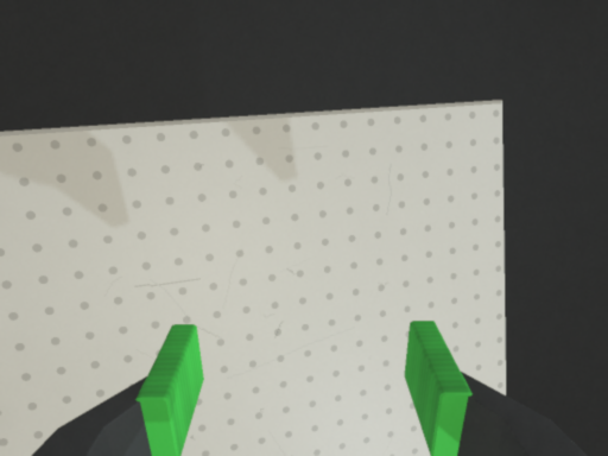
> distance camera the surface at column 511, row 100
127 centimeters
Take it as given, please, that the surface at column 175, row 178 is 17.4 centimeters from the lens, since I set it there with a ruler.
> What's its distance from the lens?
17.4 centimeters
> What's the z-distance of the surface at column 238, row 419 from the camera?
19.5 centimeters
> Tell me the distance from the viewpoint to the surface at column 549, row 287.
139.9 centimeters
